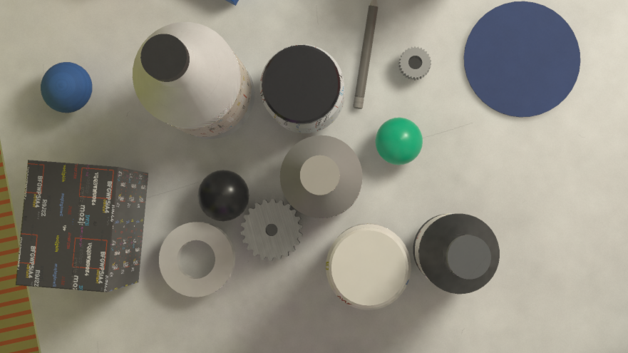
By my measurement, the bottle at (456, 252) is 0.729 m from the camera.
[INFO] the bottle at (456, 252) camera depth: 0.729 m
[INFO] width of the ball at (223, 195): 0.031 m
